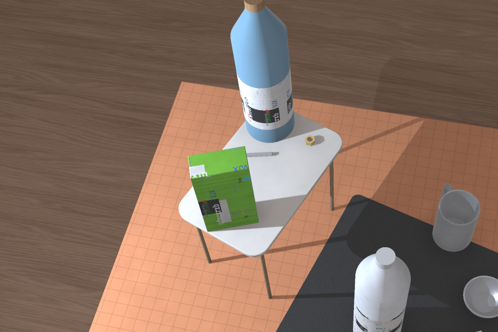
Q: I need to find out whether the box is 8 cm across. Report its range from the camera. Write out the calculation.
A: Actual size ≈ 8.7 cm
Edges: (195, 194), (251, 184)
Apparent size = √((251 - 195)² + (194 - 184)²) = 57 px
Focal length ≈ 780 px
Distance = focal length · actual size / apparent size = 780 · 8.7 / 57 = 119.1 cm
